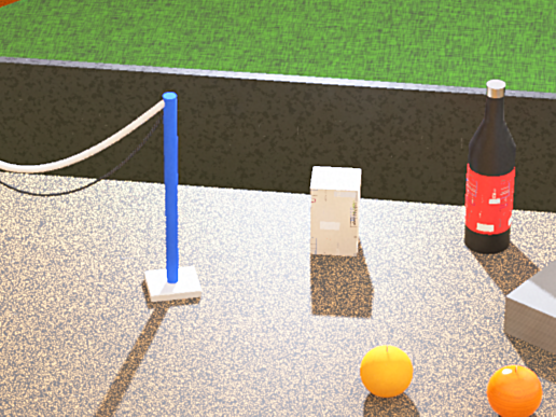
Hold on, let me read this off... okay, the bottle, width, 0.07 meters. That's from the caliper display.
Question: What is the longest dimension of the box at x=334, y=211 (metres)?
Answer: 0.14

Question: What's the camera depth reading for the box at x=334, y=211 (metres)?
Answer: 3.91

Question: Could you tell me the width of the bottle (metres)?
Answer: 0.07

